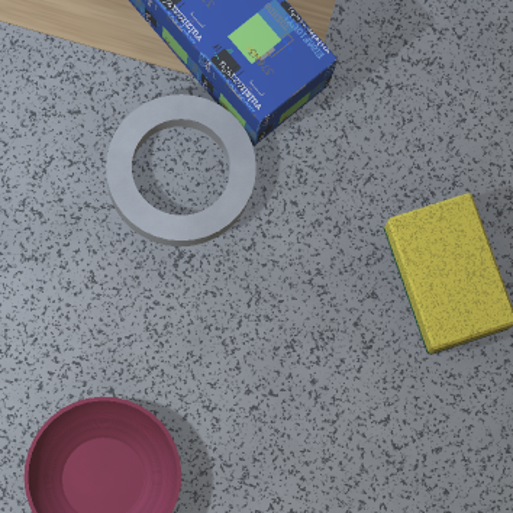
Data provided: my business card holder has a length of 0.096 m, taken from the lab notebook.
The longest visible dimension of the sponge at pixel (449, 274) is 0.11 m.
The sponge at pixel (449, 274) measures 0.07 m across.
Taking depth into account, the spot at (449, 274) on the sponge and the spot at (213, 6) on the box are 0.27 m apart.
